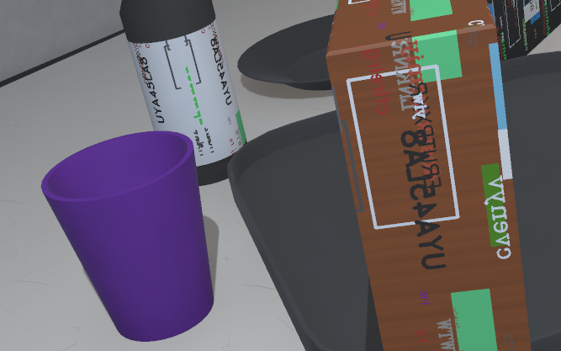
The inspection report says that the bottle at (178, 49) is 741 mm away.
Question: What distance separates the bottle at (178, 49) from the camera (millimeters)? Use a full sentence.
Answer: The distance between the lens and the bottle at (178, 49) is 741 mm.

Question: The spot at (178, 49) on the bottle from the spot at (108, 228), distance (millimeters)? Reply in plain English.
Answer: Straight-line distance, the spot at (178, 49) on the bottle to the spot at (108, 228): 247 mm.

